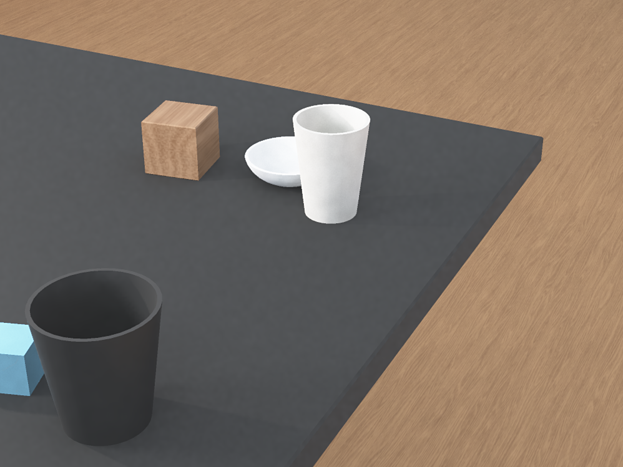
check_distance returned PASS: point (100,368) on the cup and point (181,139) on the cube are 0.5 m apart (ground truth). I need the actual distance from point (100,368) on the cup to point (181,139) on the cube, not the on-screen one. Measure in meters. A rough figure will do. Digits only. 0.5
